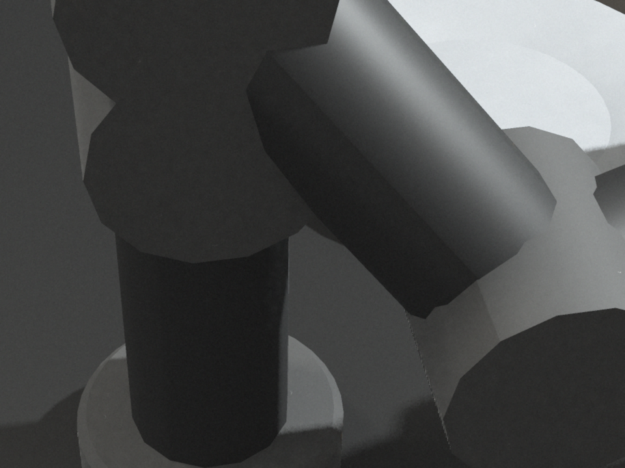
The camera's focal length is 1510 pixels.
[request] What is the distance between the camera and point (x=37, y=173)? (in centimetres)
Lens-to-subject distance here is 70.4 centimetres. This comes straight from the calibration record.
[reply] 70.4 centimetres.
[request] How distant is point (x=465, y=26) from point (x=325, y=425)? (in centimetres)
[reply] Straight line: 30.5 centimetres.
